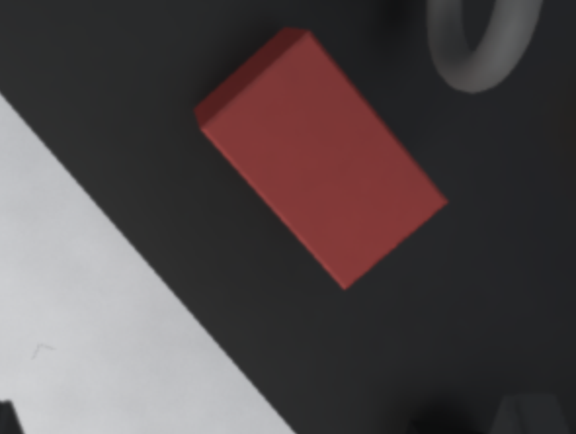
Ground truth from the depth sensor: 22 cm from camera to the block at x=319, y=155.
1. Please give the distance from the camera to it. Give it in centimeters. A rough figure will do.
22 cm.
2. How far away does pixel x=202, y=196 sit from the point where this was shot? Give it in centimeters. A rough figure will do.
~26 cm.
